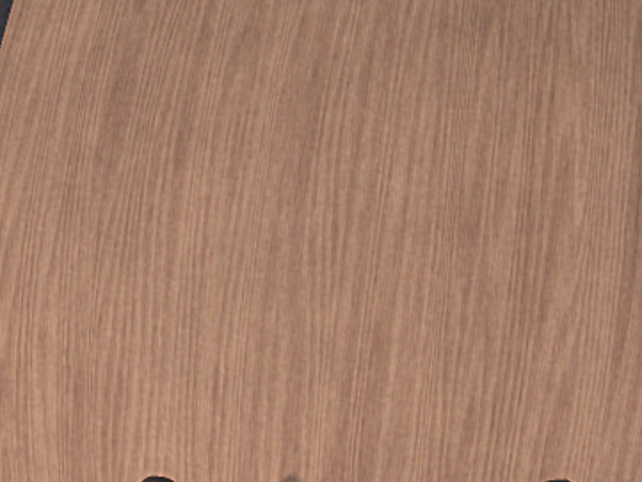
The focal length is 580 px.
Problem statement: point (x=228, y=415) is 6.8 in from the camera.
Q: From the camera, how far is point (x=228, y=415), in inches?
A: 6.8 in
